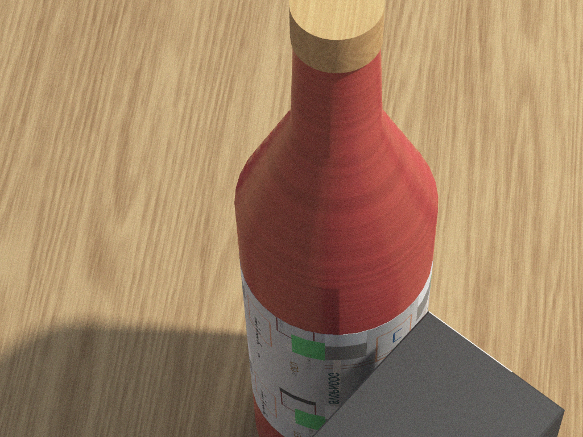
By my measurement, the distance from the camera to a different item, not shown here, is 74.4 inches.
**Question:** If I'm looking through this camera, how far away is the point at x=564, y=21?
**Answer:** Approx. 34.8 inches.

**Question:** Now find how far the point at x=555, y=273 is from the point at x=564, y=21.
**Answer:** Approx. 6.3 inches.

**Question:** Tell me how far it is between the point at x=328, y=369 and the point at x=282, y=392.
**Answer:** Approx. 1.6 inches.

